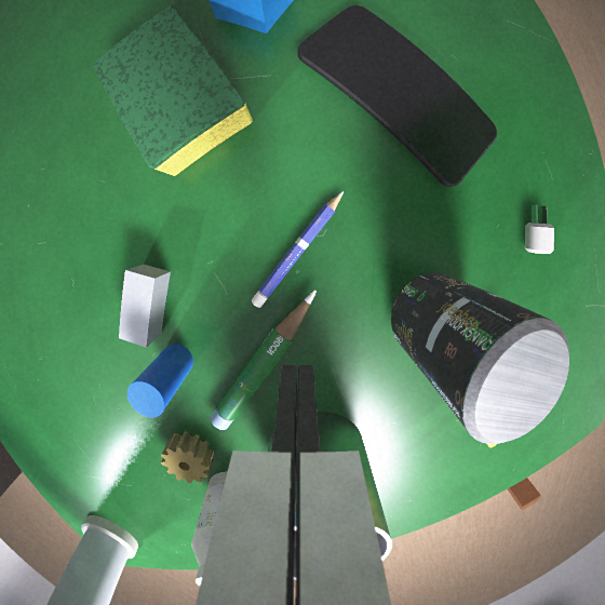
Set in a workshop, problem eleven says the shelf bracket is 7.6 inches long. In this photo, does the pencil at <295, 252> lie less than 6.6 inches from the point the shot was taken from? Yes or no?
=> No
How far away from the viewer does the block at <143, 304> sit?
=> 7.6 inches
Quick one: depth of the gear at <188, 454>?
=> 9.1 inches
